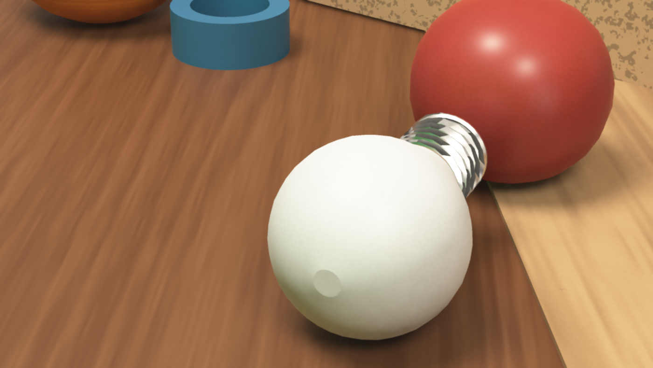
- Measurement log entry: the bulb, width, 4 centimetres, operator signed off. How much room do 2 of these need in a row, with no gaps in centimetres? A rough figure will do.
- 8 centimetres
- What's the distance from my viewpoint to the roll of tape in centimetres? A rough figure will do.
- 41 centimetres
